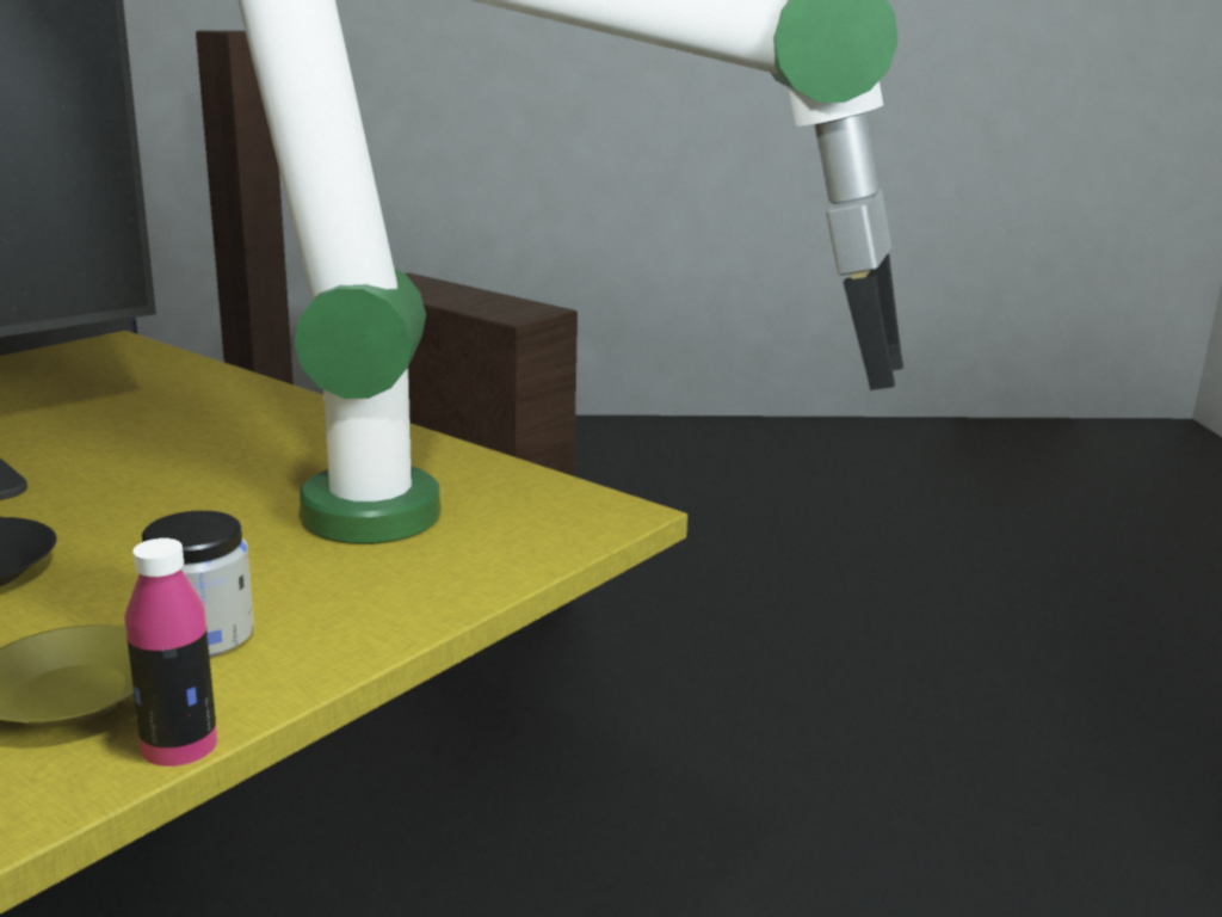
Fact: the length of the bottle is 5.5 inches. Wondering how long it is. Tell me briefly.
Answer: It's 5.5 inches long.
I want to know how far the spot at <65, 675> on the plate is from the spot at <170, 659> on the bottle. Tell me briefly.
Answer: It comes to 6.3 inches.
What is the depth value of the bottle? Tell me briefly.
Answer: It's 28 inches away.
